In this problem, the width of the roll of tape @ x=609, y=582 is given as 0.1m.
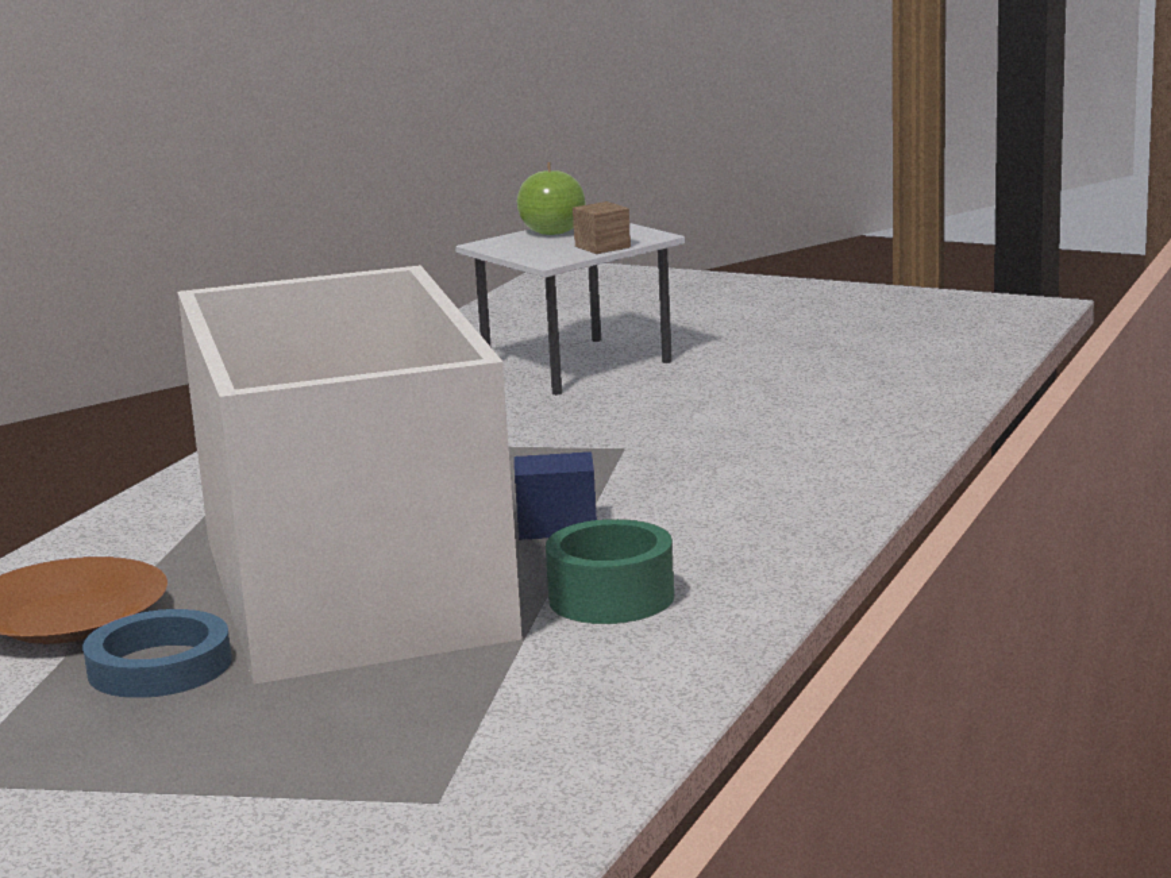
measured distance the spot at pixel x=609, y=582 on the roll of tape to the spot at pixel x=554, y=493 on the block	0.2m
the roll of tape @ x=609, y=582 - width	0.1m
